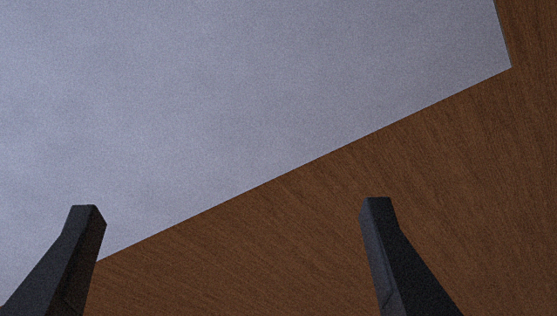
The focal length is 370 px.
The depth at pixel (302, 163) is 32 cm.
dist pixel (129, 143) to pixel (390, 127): 104 cm
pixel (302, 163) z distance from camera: 32 cm
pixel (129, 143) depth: 29 cm
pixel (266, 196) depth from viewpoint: 145 cm
